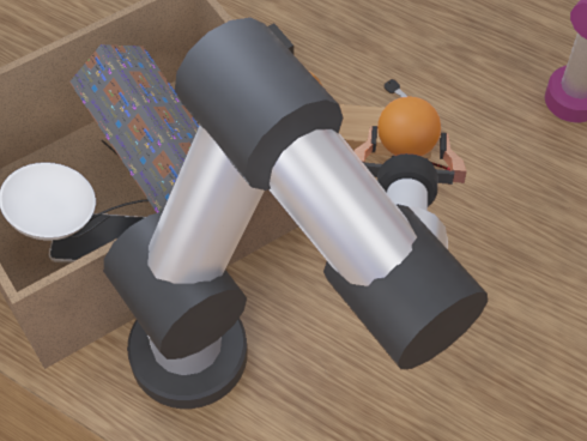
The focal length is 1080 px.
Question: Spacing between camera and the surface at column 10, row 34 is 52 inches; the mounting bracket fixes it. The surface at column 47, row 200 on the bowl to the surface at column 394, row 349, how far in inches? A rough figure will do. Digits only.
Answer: 18

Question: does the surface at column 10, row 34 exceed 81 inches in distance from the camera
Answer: no

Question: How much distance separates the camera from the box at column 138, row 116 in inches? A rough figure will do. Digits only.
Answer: 41

